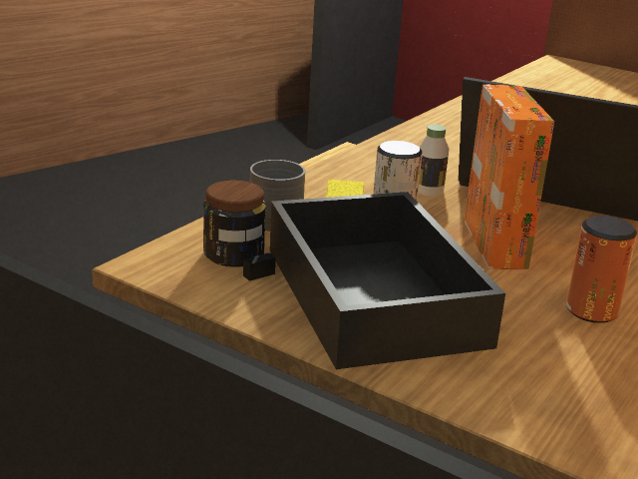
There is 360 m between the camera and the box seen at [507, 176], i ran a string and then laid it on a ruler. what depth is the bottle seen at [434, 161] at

The camera is 1.463 m from the bottle seen at [434, 161].

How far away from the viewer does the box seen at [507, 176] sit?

It looks closer to 1.204 m, so I'd double-check that 360 m.

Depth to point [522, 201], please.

It's about 1.222 m away.

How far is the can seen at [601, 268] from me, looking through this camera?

Estimated at 1.111 m.

